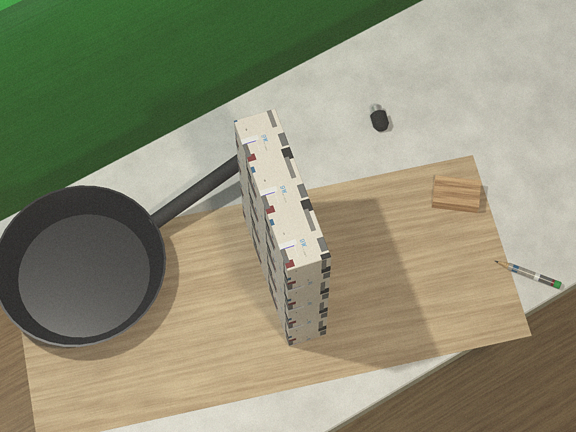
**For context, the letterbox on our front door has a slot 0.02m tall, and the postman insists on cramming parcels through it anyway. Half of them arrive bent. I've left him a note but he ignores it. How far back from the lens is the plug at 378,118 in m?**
1.77

